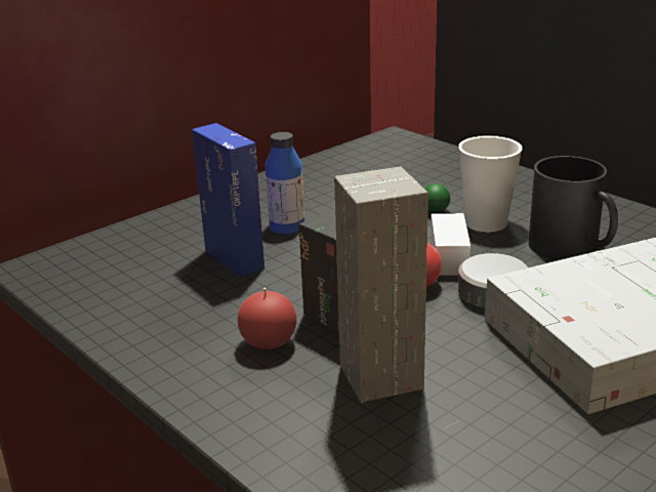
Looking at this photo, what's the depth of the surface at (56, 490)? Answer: 1448 mm
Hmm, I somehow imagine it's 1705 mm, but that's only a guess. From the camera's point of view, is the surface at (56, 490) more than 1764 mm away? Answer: no
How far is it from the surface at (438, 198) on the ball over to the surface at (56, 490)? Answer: 798 mm
